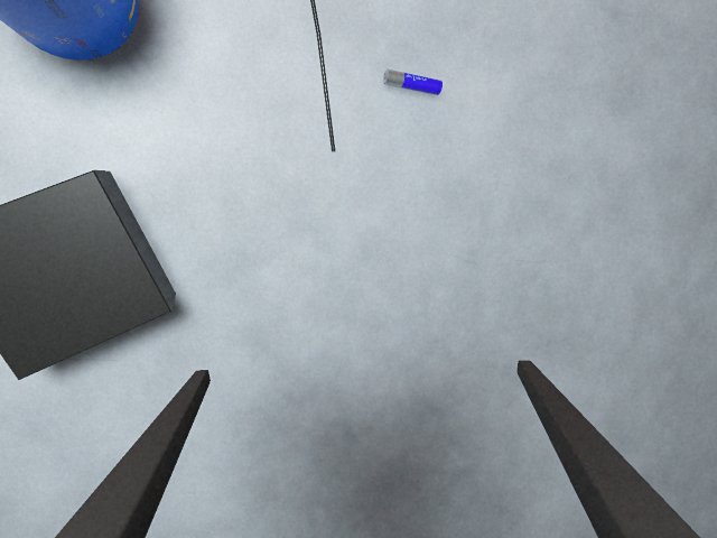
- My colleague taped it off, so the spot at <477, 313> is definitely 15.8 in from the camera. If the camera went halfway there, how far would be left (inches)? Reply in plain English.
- That would be 7.9 in.
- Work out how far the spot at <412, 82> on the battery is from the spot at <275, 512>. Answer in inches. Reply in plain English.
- Going straight from the spot at <412, 82> on the battery to the spot at <275, 512> covers 14 in.
